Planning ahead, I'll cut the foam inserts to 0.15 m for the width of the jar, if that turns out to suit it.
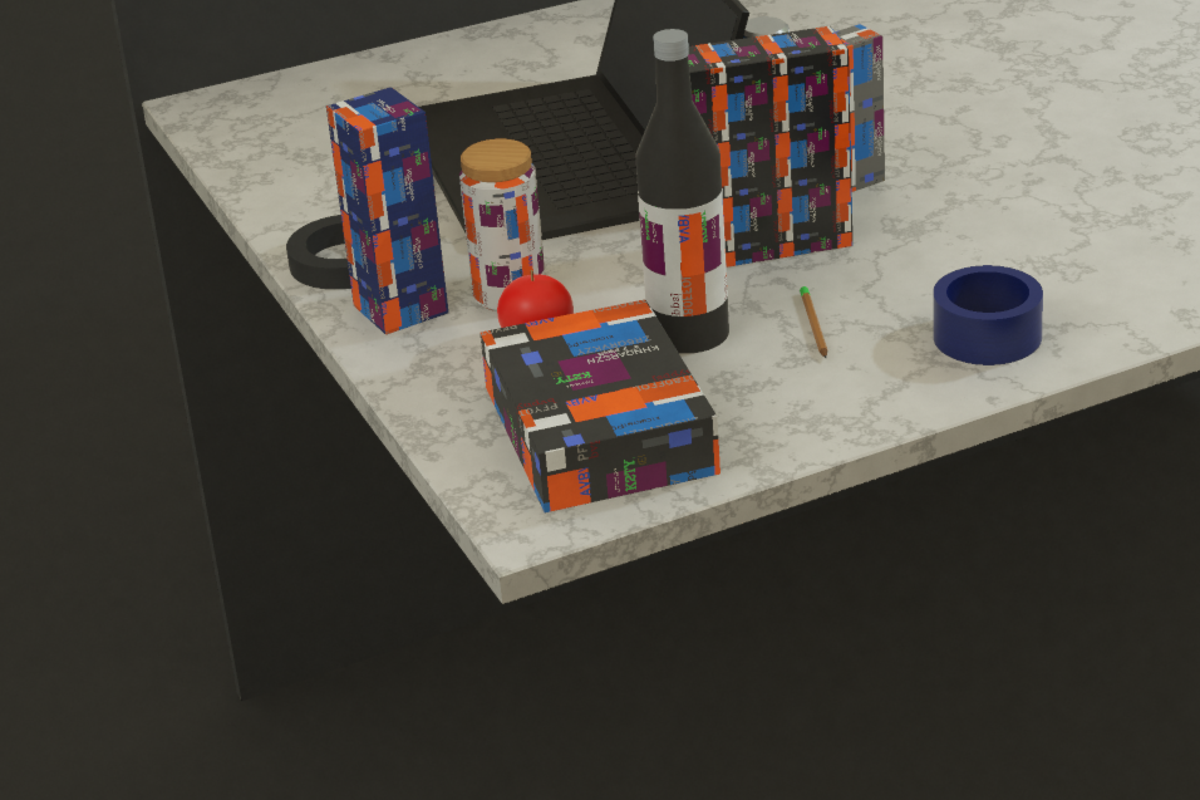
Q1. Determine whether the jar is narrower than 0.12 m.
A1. Yes

